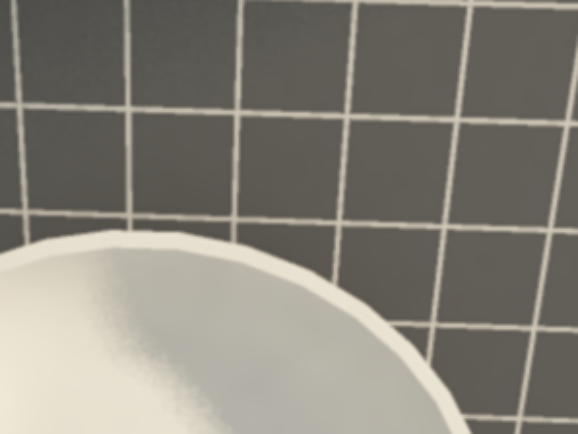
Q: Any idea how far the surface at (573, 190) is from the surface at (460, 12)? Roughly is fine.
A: approx. 4 centimetres
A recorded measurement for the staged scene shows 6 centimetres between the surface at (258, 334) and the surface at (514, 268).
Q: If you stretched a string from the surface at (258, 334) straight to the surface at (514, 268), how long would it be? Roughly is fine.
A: 6 centimetres
